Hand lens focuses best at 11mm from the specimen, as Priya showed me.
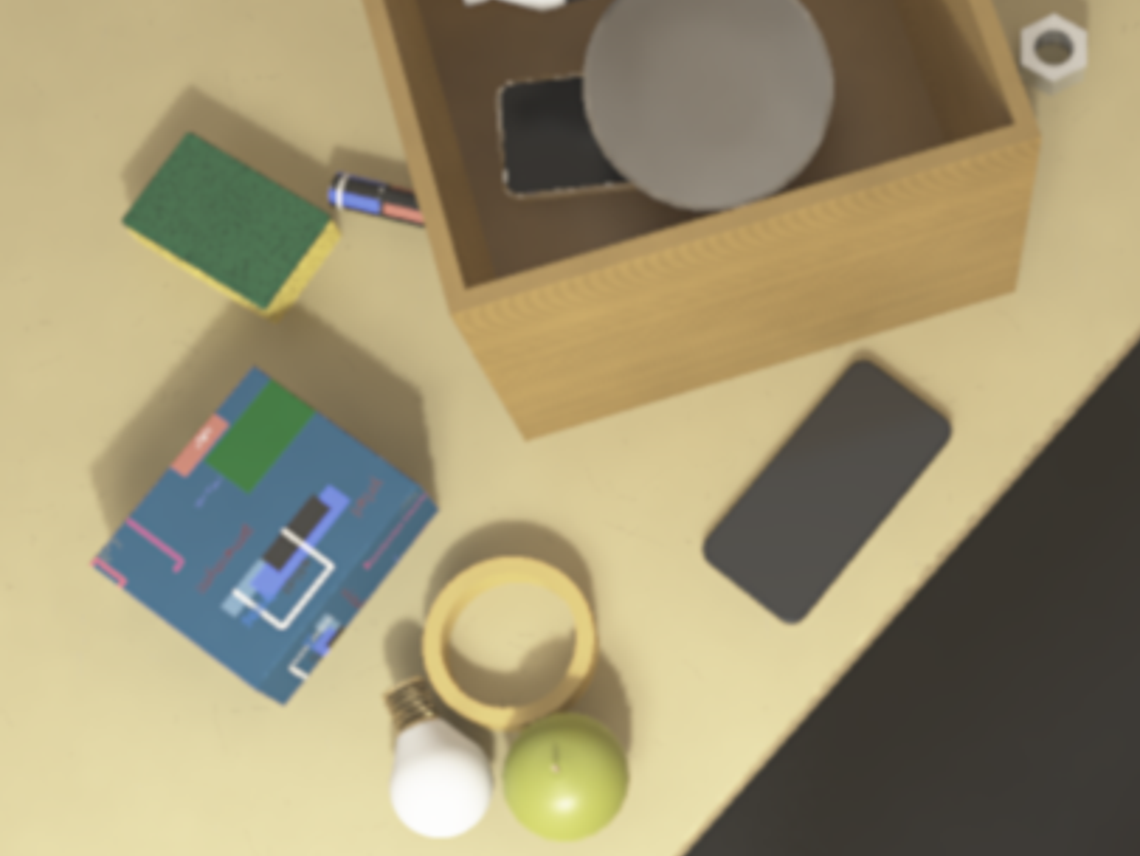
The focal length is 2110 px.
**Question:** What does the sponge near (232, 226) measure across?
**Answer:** 69mm

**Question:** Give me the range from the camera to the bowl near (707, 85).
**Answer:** 1253mm

